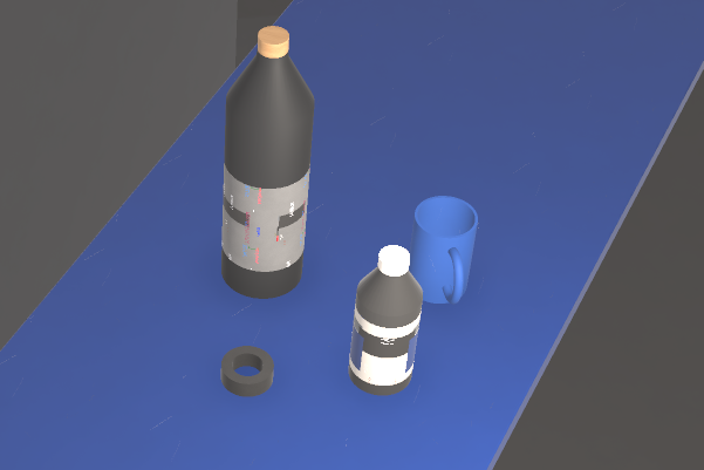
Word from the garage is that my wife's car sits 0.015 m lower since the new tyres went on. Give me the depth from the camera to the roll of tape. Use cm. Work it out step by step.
Real span ≈ 5.2 cm
Edge pixels: (221, 371), (273, 371)
Span in pixels = 273 − 221 = 52 px
Focal length ≈ 1770 px
Distance = focal length × real span ÷ span in pixels = 1770 × 5.2 ÷ 52 = 177.0 cm
